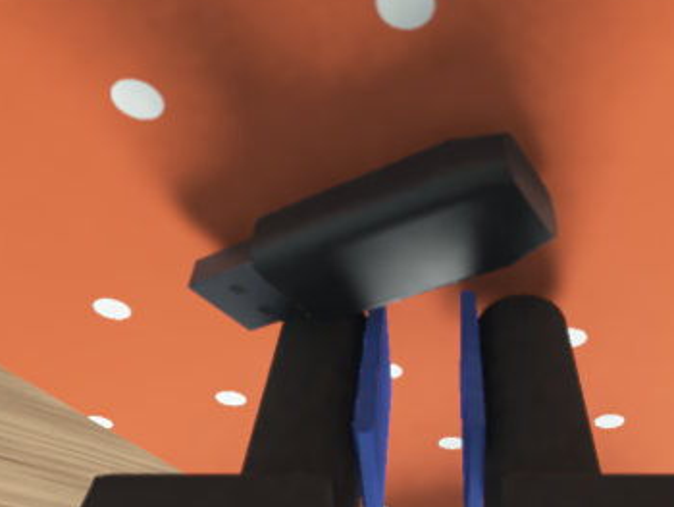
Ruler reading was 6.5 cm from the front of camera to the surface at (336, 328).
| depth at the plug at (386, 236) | 5.2 cm |
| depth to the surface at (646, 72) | 4.5 cm |
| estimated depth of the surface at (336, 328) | 6.5 cm |
